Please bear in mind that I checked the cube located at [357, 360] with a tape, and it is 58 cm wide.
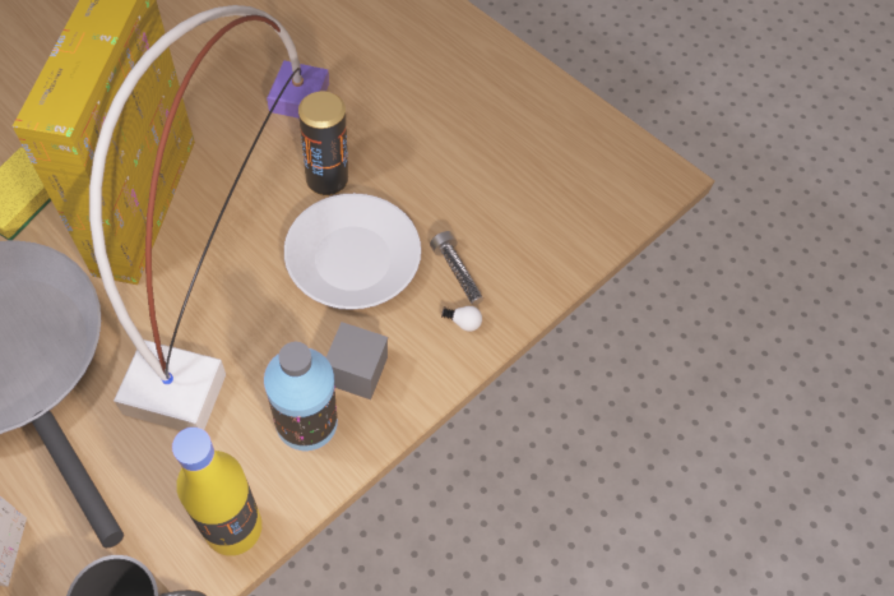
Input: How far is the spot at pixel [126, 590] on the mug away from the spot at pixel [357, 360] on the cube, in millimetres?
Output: ~320mm
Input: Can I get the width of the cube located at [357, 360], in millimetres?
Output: I think there's been a mix-up: it looks like 58mm, not 58 cm.
